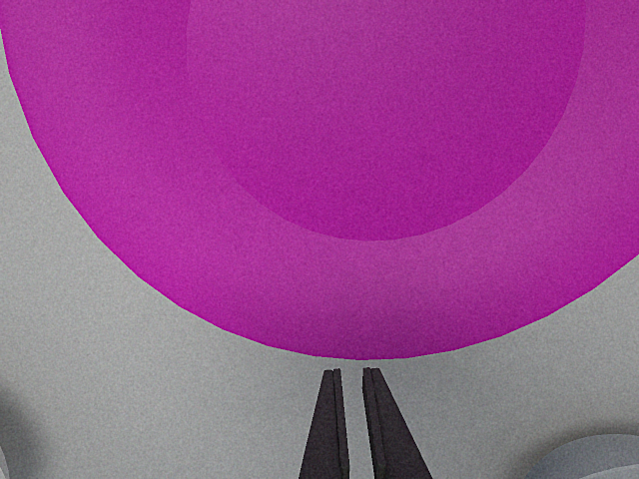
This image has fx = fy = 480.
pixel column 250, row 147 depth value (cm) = 18
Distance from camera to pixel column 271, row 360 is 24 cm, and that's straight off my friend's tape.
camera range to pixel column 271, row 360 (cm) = 24
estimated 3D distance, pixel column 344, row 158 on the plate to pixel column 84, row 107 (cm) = 9
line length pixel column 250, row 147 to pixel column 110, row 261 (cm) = 8
